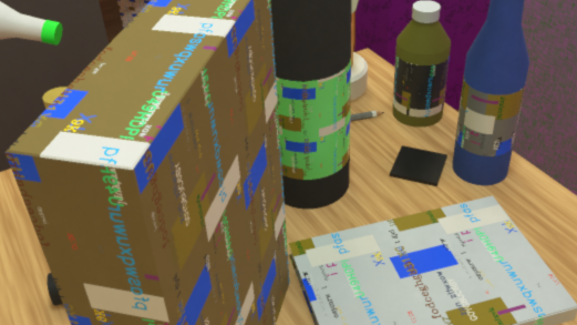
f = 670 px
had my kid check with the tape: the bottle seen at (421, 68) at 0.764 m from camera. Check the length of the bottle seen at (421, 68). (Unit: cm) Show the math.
Distance = 76.4 cm (given)
Edge pixels: (416, 127), (427, 1)
Apparent span = sqrt((427 - 416)^2 + (127 - 1)^2) = 126 px
Actual span = distance * apparent span / focal length = 76.4 * 126 / 670 = 14.4 cm
